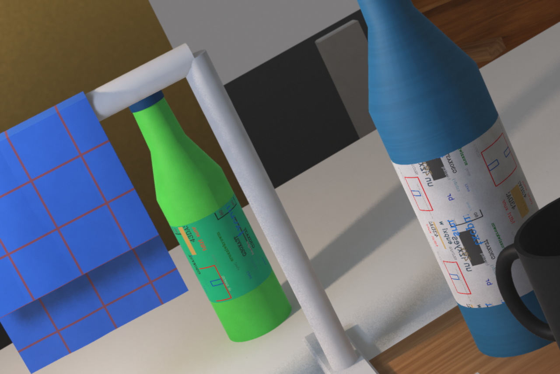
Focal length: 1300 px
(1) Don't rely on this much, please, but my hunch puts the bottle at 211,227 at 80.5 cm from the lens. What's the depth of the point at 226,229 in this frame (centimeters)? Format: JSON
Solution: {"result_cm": 106.8}
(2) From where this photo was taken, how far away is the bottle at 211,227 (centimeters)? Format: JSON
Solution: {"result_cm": 106.3}
